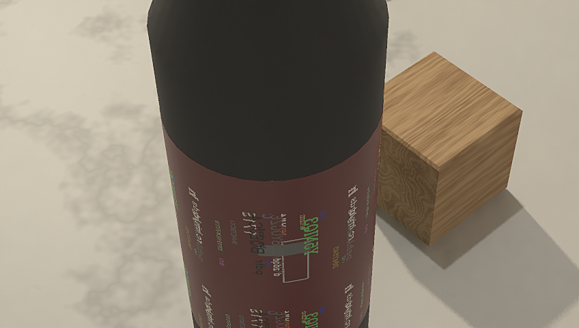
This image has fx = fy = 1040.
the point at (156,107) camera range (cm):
56.5
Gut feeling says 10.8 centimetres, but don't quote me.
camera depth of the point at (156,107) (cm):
56.5
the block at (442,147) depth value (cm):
46.5
